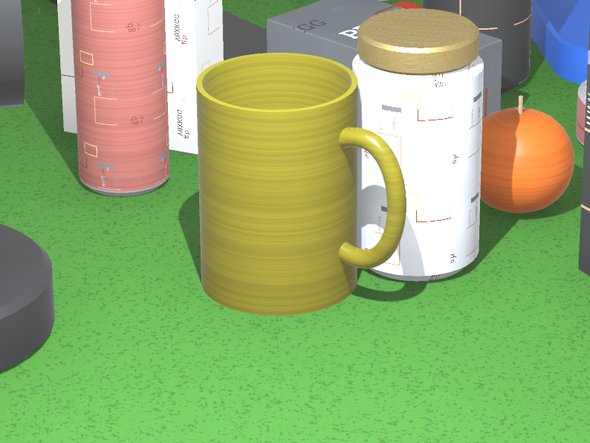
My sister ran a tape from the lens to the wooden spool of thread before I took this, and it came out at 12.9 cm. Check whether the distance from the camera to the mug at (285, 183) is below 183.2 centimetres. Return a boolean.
True
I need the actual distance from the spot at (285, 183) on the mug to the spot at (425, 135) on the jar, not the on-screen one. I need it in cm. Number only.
8.1
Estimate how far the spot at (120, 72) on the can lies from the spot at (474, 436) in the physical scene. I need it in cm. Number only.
33.9
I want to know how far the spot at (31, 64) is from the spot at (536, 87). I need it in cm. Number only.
33.2
